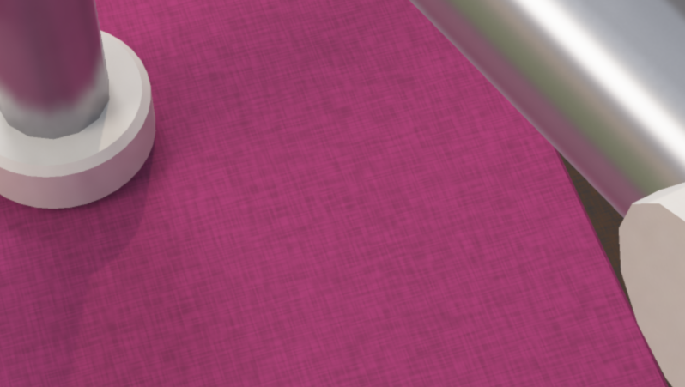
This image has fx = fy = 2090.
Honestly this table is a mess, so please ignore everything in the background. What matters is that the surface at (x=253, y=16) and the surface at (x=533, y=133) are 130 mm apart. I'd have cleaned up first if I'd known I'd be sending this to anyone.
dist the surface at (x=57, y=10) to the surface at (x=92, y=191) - 92 mm.
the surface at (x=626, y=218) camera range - 432 mm.
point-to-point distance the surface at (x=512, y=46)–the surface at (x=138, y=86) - 396 mm.
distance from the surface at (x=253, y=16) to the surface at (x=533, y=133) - 130 mm.
